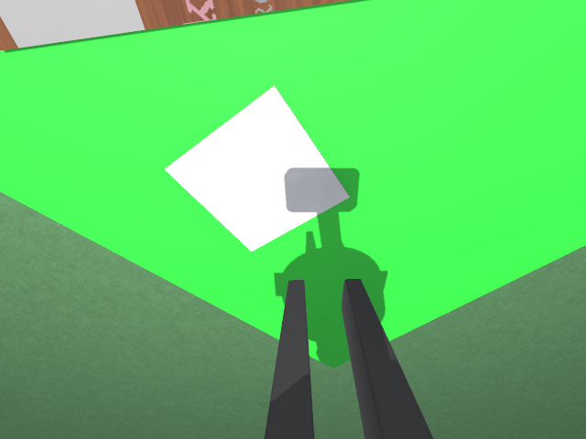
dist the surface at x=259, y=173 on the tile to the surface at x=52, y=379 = 232 cm
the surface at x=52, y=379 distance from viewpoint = 177 cm
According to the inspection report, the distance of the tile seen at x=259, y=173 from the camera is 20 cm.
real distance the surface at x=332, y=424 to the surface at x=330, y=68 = 273 cm
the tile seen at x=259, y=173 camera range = 20 cm
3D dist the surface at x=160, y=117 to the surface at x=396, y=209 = 17 cm
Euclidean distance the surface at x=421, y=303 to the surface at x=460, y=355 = 182 cm
